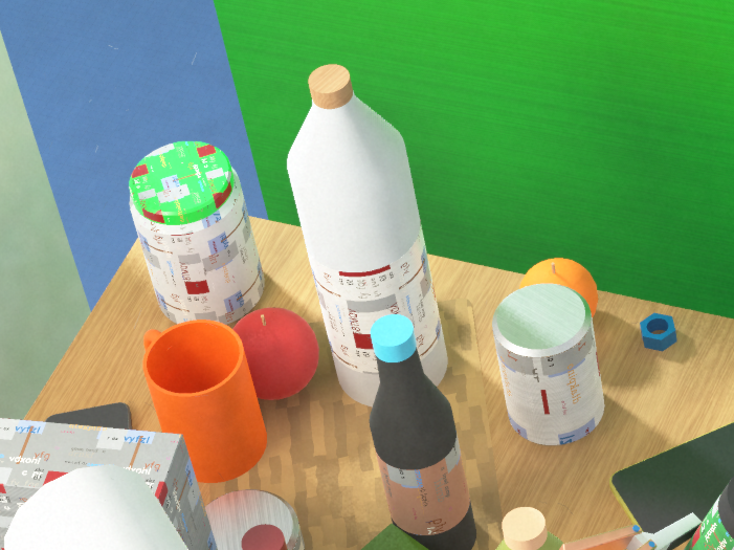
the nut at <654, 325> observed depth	2.38 meters
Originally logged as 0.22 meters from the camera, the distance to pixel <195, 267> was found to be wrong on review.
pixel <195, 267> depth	2.4 meters
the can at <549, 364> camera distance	2.25 meters
